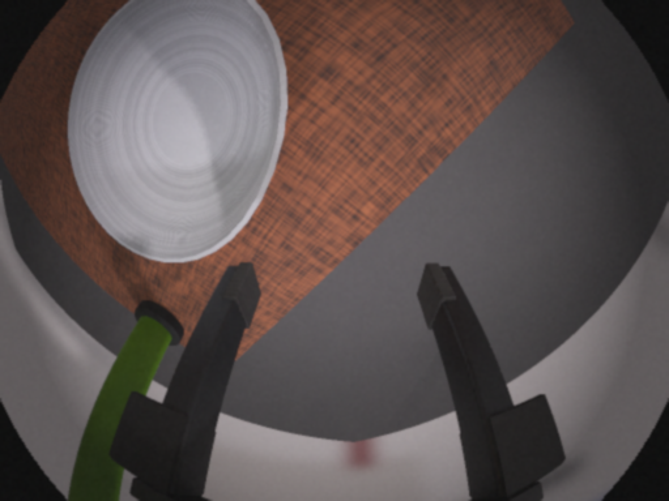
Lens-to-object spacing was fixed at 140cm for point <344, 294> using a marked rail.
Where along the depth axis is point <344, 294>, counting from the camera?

The depth is 140cm.

